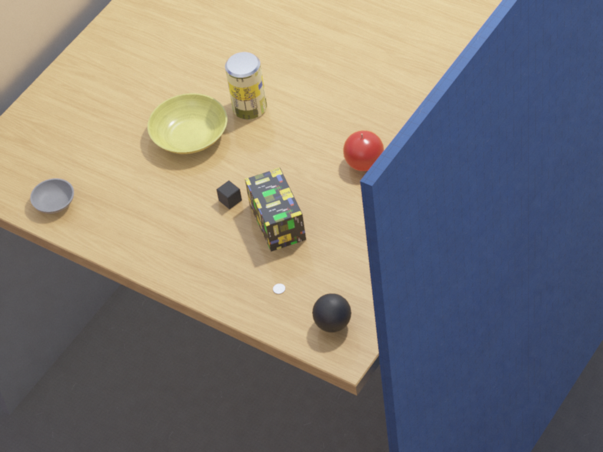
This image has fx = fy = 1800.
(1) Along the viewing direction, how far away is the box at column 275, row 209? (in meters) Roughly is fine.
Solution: 3.2 m
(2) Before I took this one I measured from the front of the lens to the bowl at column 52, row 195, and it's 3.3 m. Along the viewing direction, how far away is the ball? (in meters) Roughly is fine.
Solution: 3 m
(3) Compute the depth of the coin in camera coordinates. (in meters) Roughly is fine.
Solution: 3.1 m
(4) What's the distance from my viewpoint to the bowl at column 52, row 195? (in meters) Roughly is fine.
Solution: 3.3 m
